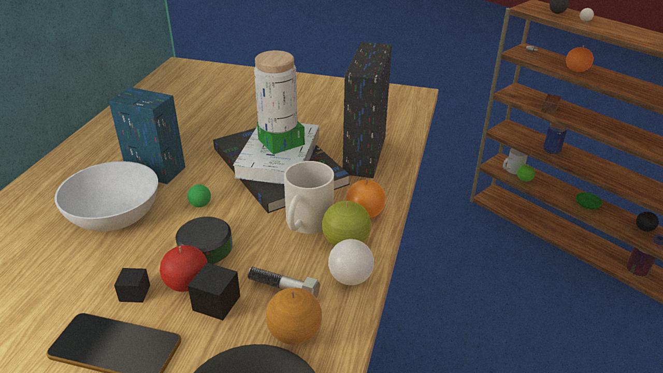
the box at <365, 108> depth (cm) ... 97.6
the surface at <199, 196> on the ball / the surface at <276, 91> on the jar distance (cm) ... 22.1
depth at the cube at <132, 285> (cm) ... 78.1
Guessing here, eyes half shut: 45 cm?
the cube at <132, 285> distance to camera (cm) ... 78.1
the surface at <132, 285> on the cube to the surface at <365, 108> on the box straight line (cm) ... 47.4
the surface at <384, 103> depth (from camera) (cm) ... 106.3
